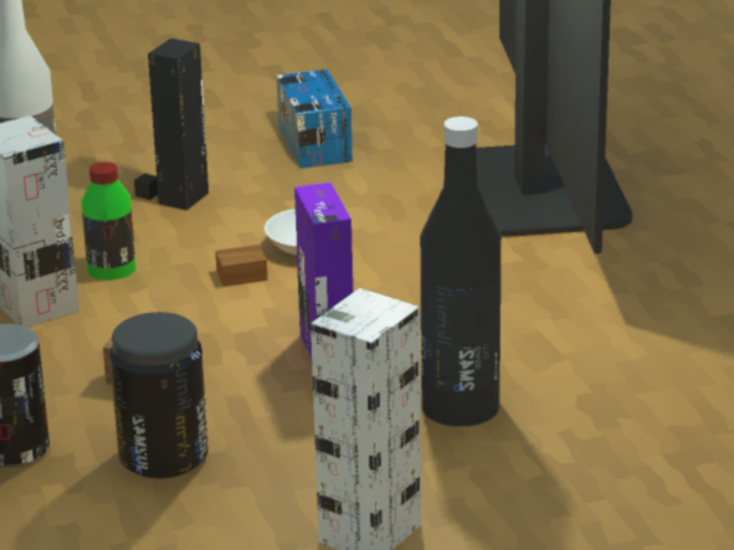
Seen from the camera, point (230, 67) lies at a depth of 289 centimeters.
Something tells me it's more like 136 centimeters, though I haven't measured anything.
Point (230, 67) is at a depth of 289 centimeters.
